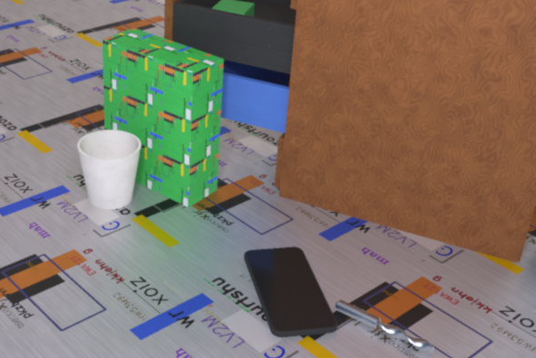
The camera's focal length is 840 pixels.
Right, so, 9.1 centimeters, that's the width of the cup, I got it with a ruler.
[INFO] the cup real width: 9.1 centimeters
